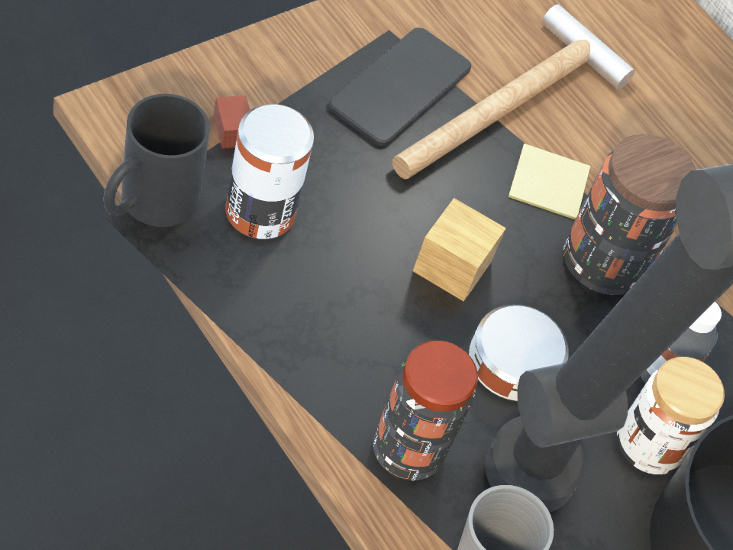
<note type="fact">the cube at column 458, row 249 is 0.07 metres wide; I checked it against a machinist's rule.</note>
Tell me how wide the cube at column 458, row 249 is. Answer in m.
0.07 metres
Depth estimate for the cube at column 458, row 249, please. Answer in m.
1.51 metres
